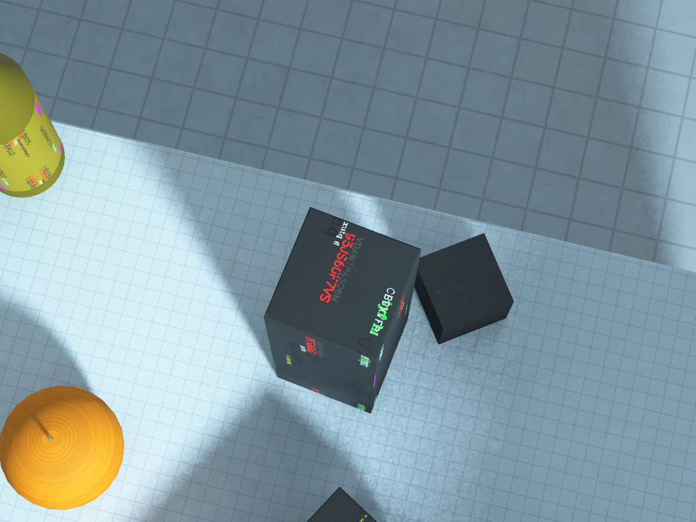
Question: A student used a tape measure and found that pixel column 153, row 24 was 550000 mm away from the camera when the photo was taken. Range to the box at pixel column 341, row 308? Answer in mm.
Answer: ~870 mm

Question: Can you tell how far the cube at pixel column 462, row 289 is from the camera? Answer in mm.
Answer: ~1017 mm

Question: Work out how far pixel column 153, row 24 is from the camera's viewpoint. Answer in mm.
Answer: That 550000 mm doesn't fit this picture. I'd estimate 1843 mm.

